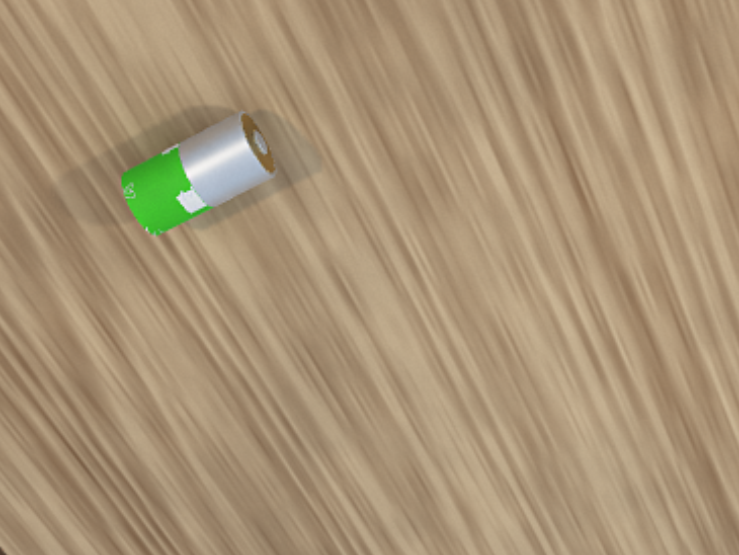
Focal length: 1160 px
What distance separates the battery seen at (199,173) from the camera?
around 16.1 inches
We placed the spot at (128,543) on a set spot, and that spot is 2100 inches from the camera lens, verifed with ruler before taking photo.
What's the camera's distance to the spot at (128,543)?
I think there's been a mix-up: it looks like 20.6 inches, not 2100 inches.
